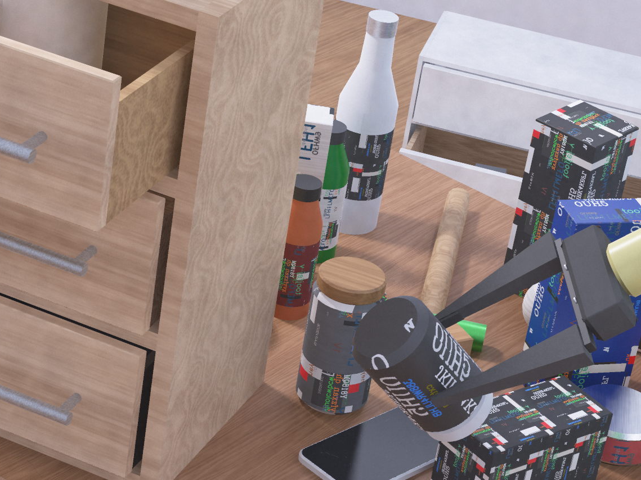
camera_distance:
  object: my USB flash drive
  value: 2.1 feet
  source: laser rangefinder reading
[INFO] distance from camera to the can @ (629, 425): 5.9 feet
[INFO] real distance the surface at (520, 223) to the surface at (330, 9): 8.2 feet
